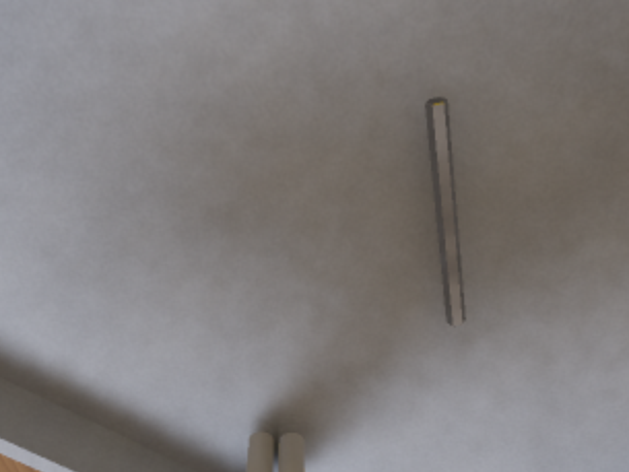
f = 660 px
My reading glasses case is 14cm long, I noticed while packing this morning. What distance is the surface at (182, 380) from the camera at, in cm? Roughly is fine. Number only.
13
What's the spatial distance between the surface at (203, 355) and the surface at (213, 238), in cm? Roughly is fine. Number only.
3
